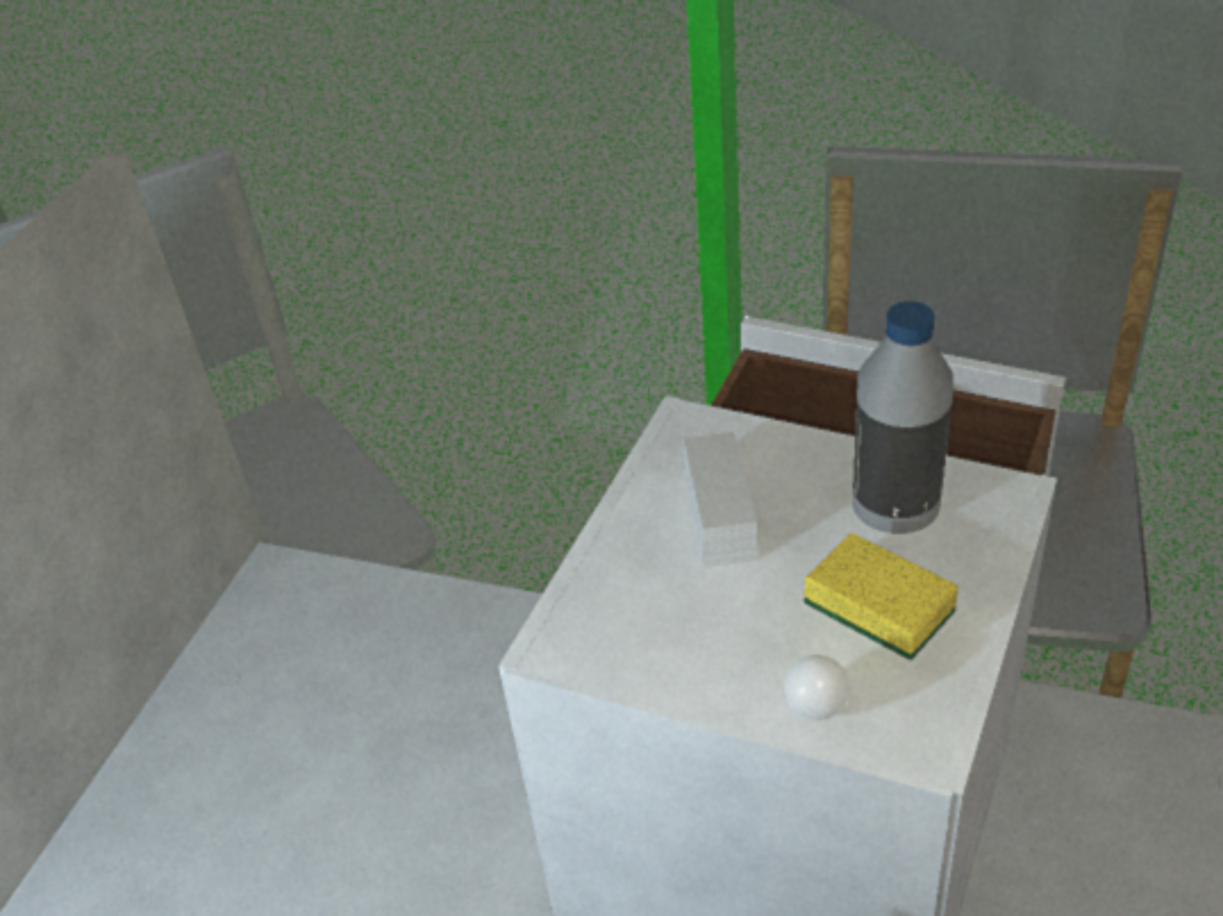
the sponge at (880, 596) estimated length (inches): 3.5
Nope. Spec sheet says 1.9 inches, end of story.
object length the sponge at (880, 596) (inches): 1.9
